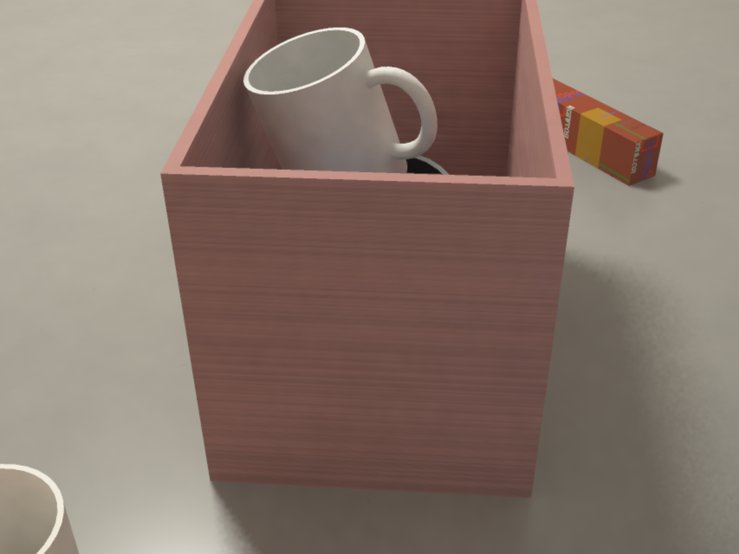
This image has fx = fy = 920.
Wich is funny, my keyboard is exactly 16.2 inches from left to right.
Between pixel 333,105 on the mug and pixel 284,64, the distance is 3 inches.
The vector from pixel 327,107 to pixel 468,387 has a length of 7.3 inches.
